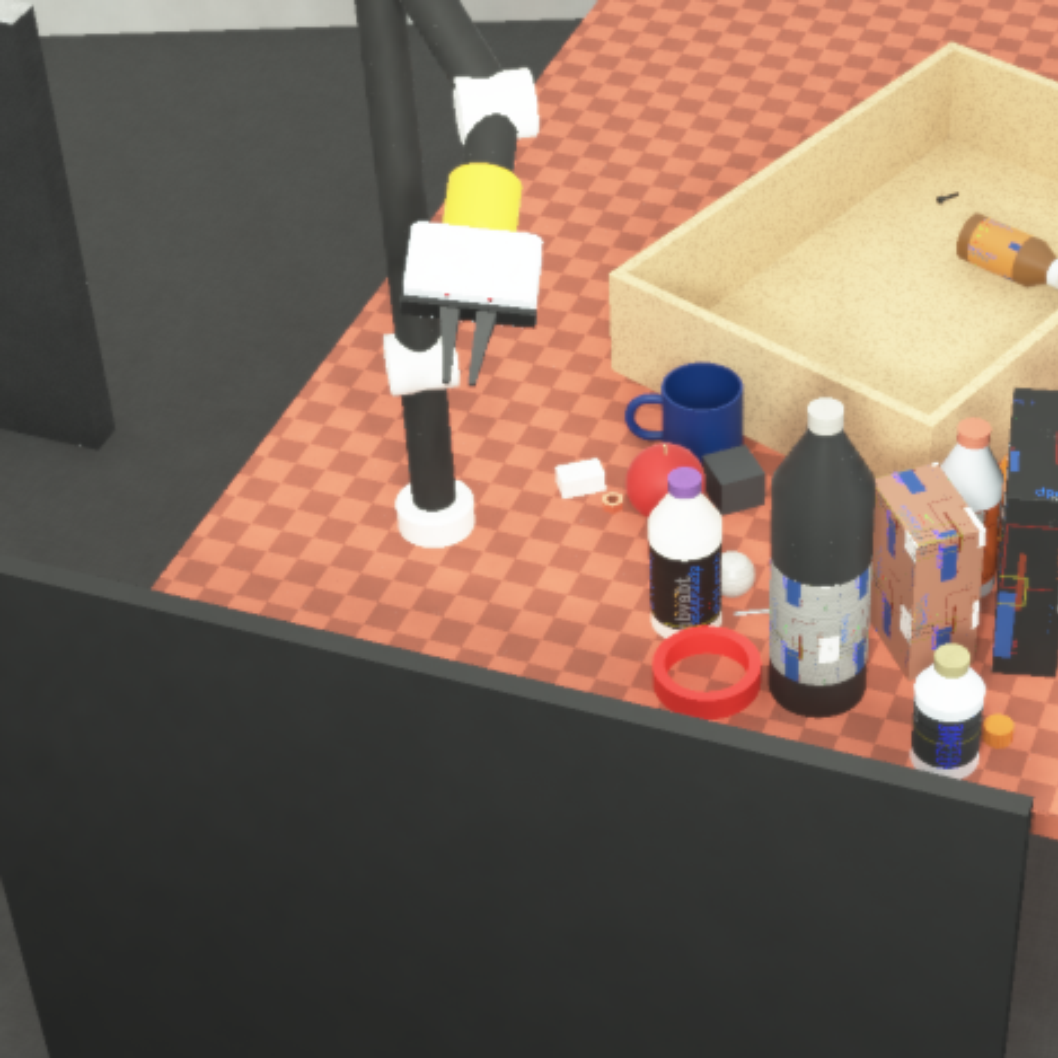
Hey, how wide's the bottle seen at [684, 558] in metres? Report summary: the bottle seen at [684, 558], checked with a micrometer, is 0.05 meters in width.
0.05 meters

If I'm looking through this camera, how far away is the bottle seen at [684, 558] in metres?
1.84 meters

